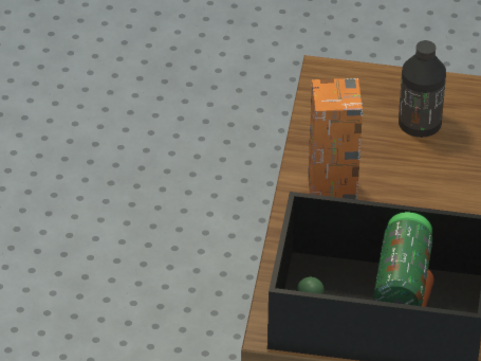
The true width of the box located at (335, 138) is 0.07 m.
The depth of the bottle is 3.98 m.
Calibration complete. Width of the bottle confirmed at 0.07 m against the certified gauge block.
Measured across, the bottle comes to 0.07 m.
